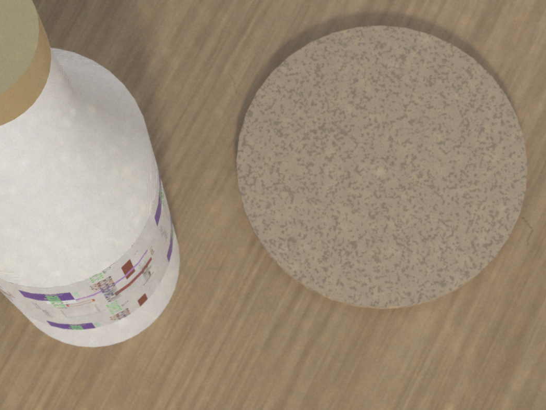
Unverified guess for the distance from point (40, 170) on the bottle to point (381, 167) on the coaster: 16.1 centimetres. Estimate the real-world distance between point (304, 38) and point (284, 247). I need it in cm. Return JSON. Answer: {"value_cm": 7.9}
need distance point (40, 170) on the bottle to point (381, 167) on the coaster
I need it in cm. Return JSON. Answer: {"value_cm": 20.2}
